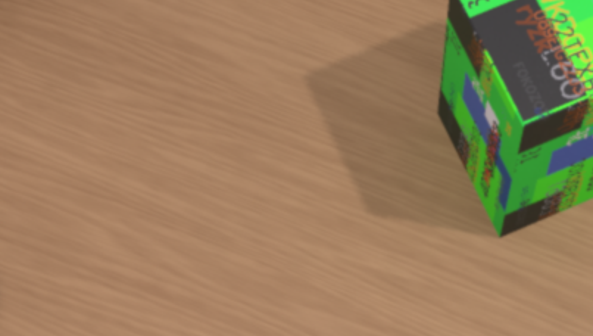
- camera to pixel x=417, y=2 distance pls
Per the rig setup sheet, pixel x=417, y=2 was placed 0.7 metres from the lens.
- 0.7 metres
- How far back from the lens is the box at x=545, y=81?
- 0.574 metres
